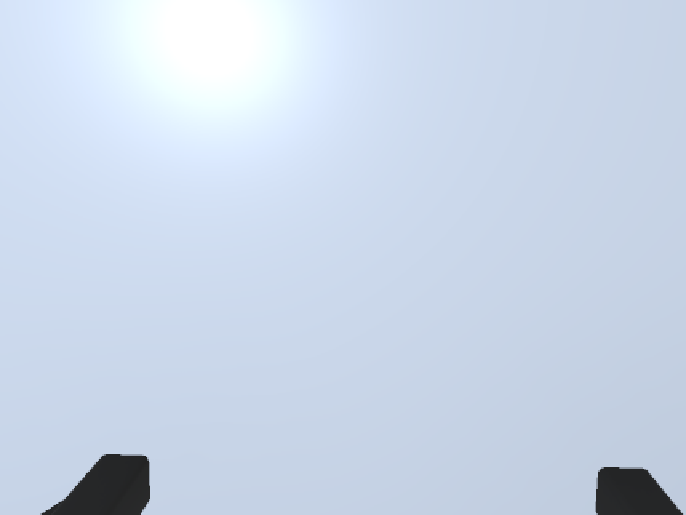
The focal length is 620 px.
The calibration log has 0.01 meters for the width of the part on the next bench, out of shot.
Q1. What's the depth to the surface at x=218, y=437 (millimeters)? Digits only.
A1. 142

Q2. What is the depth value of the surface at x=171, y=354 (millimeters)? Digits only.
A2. 138

